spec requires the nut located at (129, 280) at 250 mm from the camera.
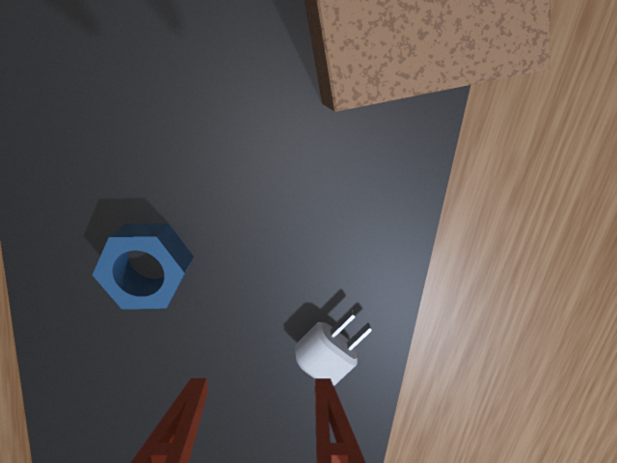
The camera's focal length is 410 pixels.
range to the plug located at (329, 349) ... 215 mm
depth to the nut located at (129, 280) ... 212 mm
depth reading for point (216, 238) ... 217 mm
